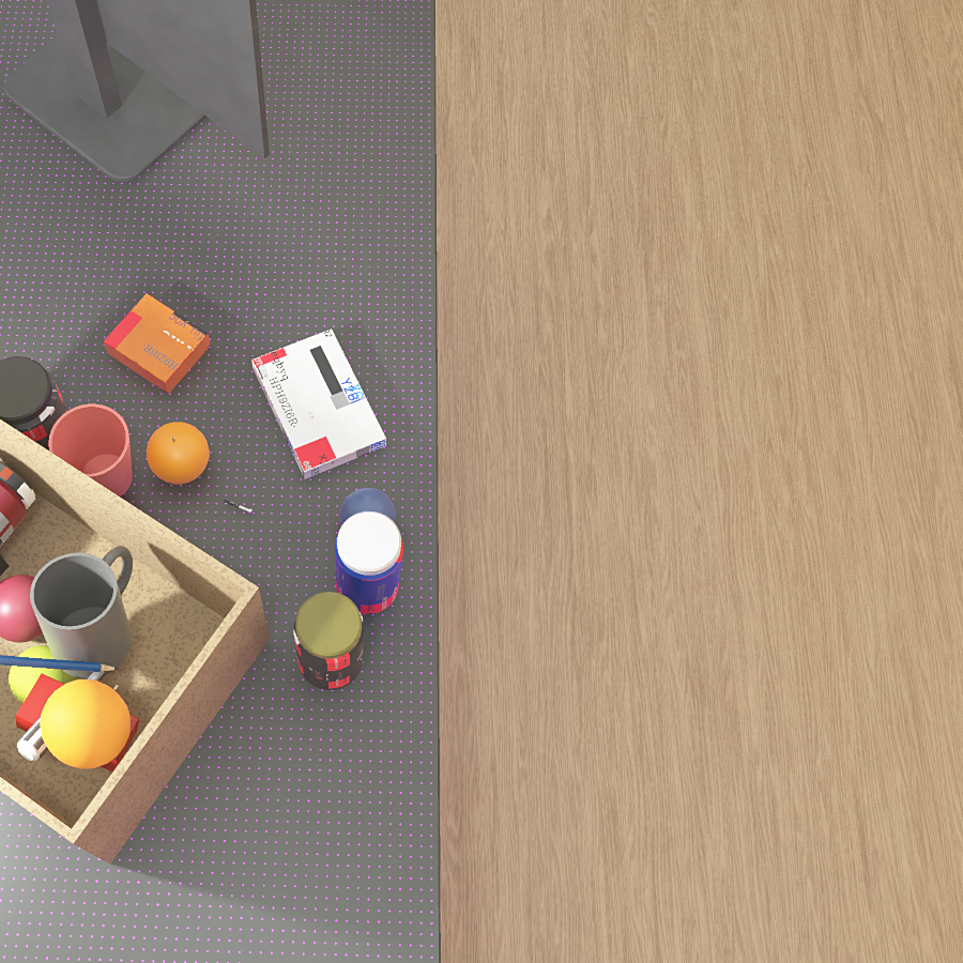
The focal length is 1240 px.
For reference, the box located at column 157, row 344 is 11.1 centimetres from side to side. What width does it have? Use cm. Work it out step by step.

Actual size = 11.1 cm (your figure)
Answer: 11.1 cm
